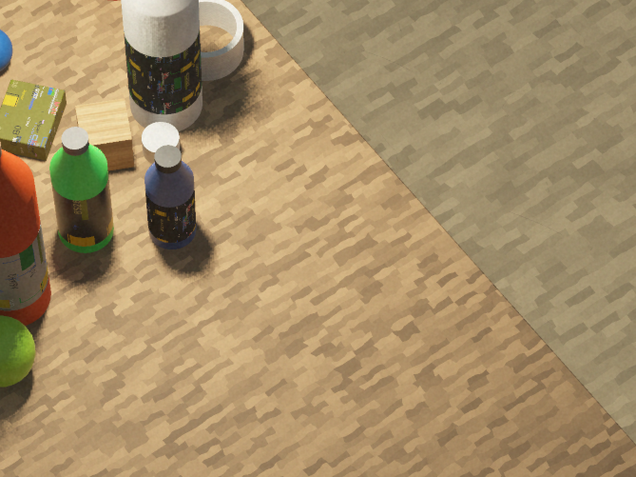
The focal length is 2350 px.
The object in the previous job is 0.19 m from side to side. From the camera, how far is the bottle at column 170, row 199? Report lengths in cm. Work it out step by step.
Actual size ≈ 5.5 cm
Endpoints: (145, 198), (194, 195)
Apparent size = √((194 - 145)² + (198 - 195)²) = 49 px
Depth = focal length · actual size / apparent size = 2350 · 5.5 / 49 = 263.8 cm
